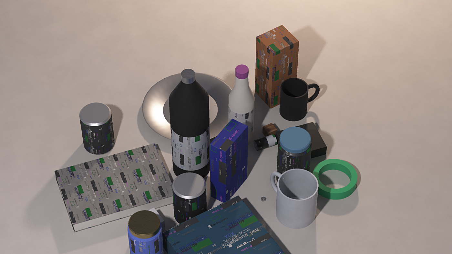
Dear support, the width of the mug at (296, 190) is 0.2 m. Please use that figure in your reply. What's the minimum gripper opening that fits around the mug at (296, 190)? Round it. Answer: 0.2 m
